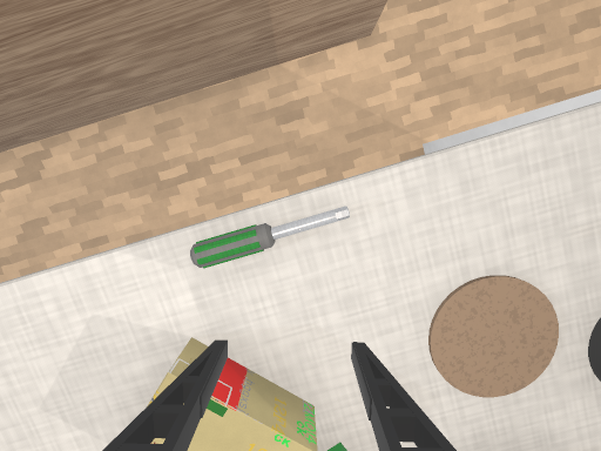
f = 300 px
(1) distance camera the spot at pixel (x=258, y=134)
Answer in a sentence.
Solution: The scene depth at the spot at pixel (x=258, y=134) is 902 mm.
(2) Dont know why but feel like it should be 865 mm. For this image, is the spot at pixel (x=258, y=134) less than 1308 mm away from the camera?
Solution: Yes
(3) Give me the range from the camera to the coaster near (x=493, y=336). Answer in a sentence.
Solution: The camera sees the coaster near (x=493, y=336) at a depth of 242 mm.
